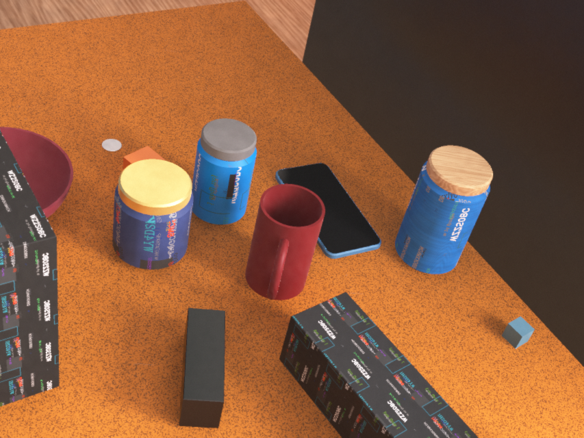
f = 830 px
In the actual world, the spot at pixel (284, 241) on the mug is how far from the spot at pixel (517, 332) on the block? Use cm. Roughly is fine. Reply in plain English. Estimated: 28 cm.
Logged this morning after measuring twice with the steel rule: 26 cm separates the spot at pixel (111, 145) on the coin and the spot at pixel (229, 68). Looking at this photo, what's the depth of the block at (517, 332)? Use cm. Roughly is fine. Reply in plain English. That's 91 cm.
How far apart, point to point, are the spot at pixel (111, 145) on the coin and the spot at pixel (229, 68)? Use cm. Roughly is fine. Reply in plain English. Straight line: 26 cm.
